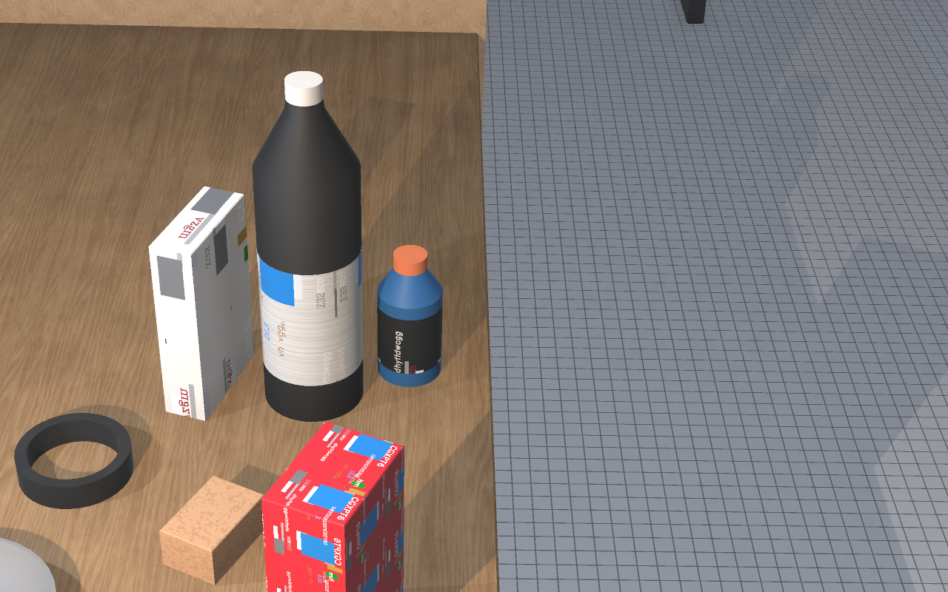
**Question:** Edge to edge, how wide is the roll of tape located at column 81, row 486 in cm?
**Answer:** Looks like 9 cm.

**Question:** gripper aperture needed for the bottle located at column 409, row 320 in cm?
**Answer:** That'd be about 6 cm.

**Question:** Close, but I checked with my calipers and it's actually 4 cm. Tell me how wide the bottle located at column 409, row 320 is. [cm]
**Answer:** 4 cm wide.

